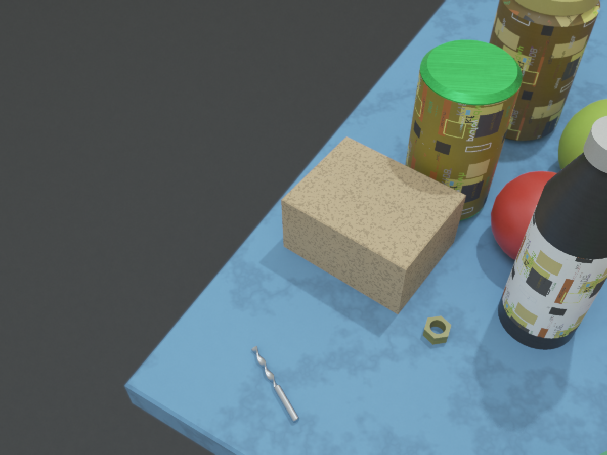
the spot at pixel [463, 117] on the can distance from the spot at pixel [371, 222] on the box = 9 centimetres
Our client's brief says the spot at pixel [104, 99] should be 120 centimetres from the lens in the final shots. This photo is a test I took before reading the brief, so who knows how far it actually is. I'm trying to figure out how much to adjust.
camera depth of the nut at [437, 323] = 45 centimetres
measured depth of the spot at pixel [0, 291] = 140 centimetres
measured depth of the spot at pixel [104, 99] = 179 centimetres
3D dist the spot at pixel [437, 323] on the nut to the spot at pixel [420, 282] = 3 centimetres
